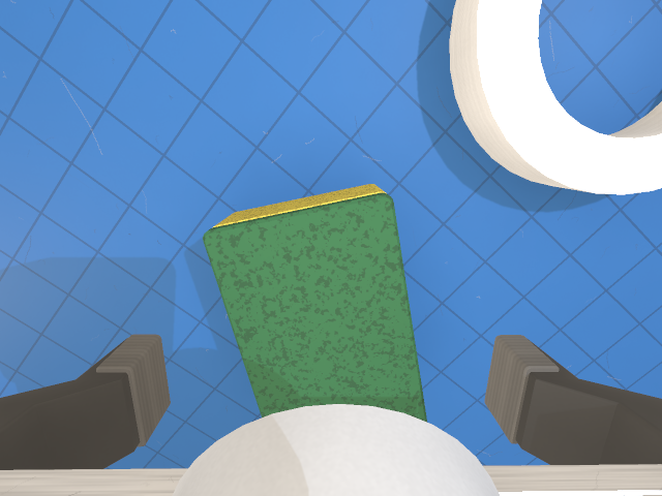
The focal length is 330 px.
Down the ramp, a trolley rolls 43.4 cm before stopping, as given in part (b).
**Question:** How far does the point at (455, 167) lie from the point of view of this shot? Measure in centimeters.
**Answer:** 13.9 cm.

